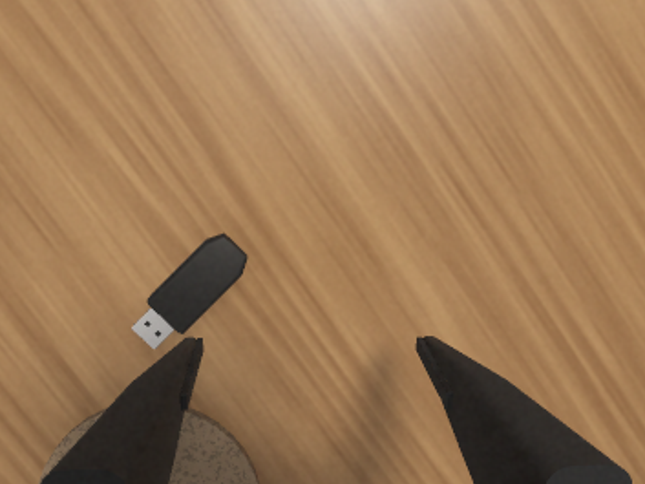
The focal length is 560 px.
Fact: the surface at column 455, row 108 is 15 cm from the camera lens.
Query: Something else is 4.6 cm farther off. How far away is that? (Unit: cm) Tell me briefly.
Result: That comes to 19.6 cm.
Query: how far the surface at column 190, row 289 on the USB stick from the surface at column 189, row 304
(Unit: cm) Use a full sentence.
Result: The vector from the surface at column 190, row 289 on the USB stick to the surface at column 189, row 304 has a length of 0.4 cm.
